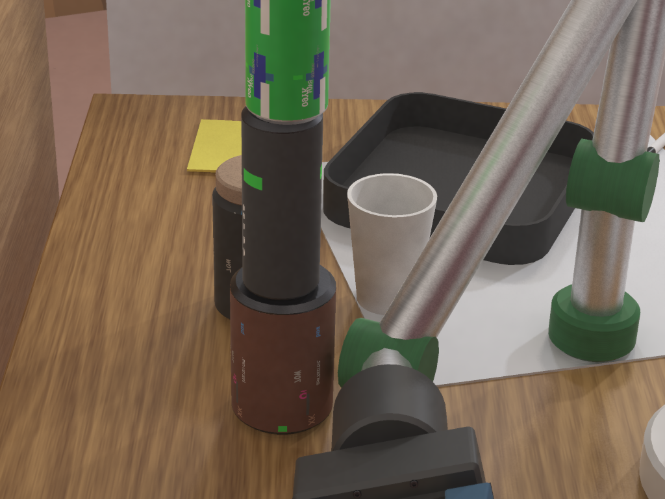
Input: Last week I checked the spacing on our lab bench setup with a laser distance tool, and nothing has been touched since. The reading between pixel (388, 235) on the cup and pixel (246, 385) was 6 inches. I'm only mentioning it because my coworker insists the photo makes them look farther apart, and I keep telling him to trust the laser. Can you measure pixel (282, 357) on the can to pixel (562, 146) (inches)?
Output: 17.1 inches
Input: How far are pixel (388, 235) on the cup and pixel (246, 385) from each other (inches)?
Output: 6 inches
